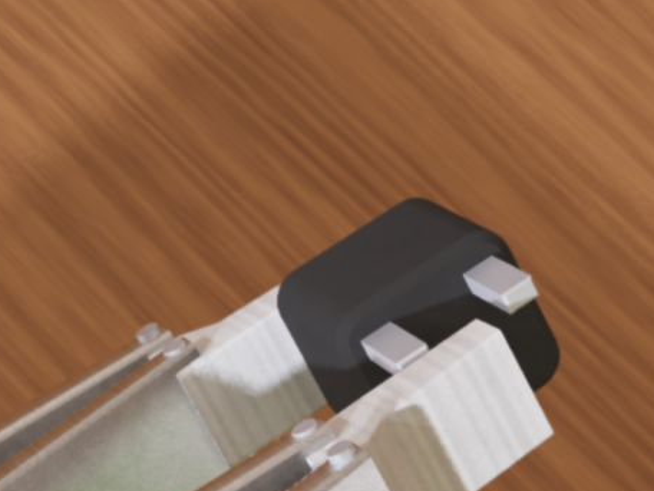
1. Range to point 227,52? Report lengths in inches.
Looks like 64.9 inches.
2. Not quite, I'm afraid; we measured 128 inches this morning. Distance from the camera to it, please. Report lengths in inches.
Depth: 128 inches.
